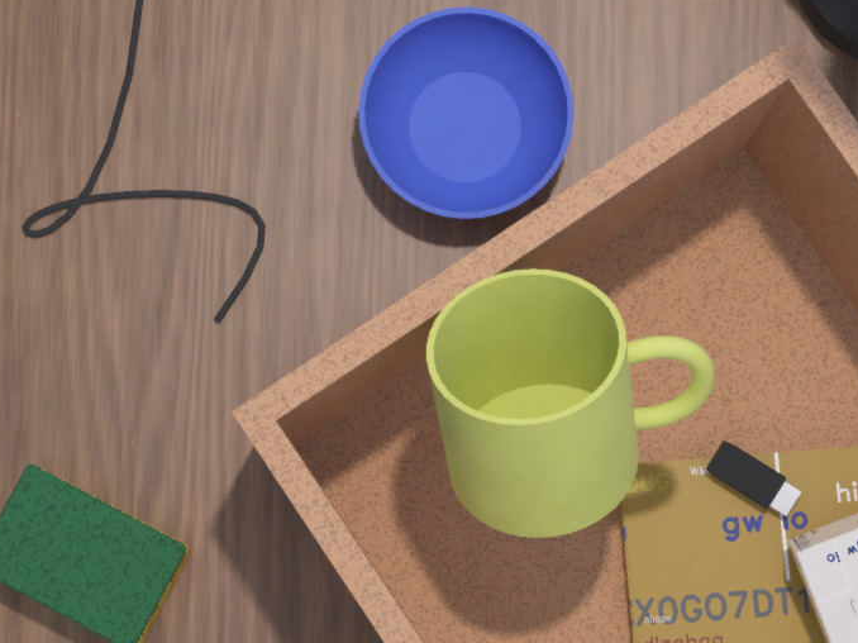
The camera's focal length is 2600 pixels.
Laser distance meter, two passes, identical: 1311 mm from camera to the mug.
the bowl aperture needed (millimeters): 115
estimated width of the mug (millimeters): 125
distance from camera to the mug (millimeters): 1311
